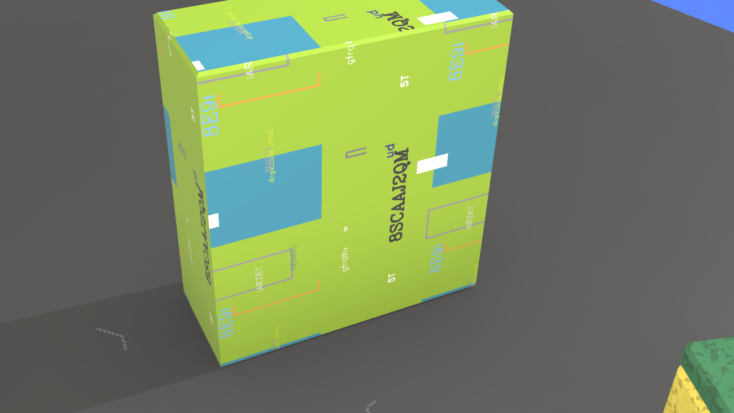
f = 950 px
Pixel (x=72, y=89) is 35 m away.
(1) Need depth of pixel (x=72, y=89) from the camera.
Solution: 35 m can't be right. It looks like about 34.9 cm.
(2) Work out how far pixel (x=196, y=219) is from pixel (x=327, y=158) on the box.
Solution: roughly 3.5 cm
